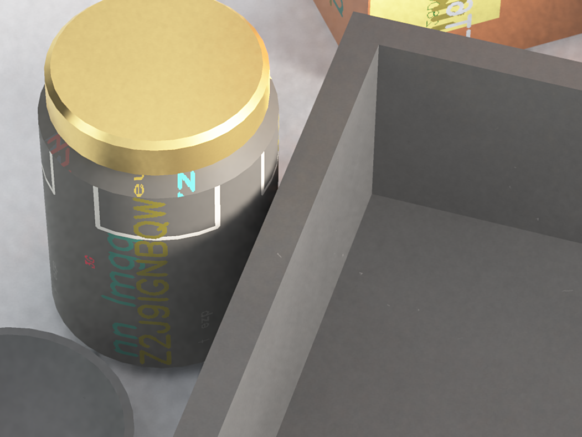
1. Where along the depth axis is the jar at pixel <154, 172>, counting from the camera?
85.2 centimetres
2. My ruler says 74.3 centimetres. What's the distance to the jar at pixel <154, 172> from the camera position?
74.3 centimetres
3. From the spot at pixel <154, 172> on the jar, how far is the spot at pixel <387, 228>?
11.6 centimetres
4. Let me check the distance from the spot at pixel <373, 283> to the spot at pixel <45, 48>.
14.1 centimetres
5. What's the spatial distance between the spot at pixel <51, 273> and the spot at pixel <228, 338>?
9.4 centimetres
